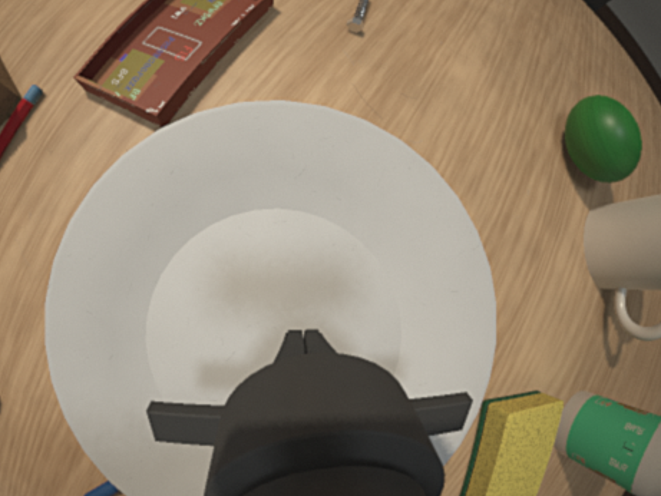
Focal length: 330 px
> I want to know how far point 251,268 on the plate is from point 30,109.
17.9 cm
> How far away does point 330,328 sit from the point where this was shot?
15.6 cm
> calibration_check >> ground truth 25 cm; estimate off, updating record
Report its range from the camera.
25 cm
